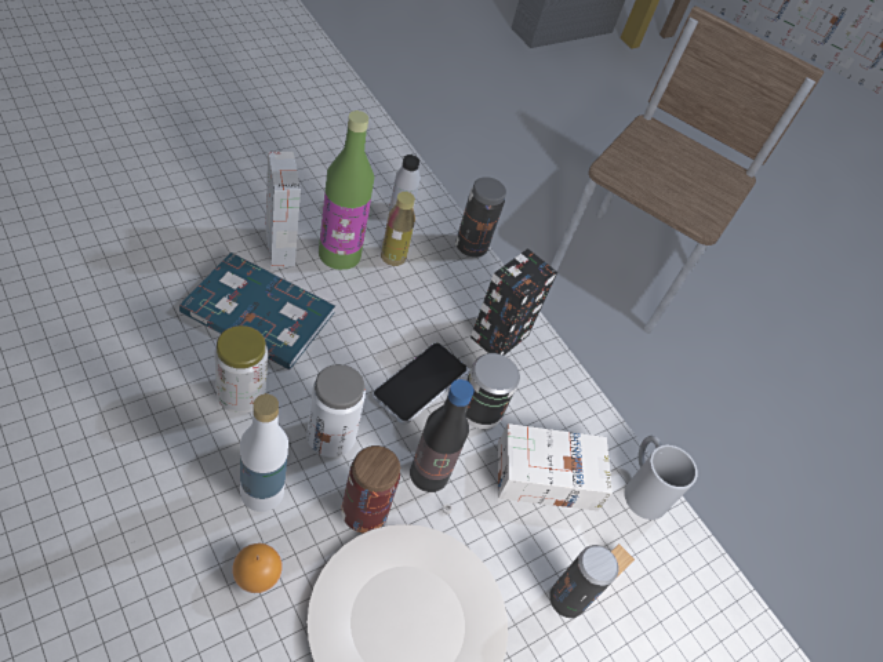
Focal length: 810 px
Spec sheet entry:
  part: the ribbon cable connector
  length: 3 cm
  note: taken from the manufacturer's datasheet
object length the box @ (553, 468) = 16 cm
